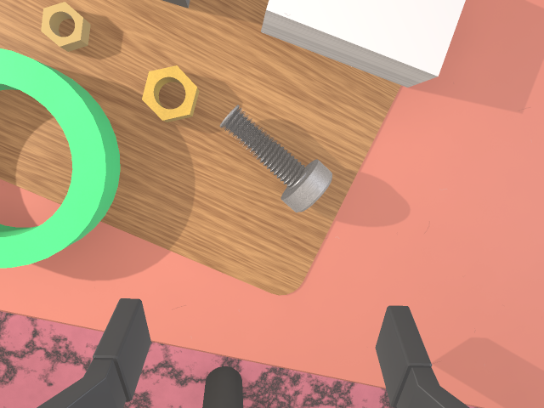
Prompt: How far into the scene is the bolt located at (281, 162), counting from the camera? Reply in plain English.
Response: Maybe 7.8 inches.

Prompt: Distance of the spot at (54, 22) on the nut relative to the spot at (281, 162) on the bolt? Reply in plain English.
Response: My estimate is 5.5 inches.

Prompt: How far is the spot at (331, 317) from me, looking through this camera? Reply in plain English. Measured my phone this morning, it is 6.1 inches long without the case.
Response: 9.3 inches or so.

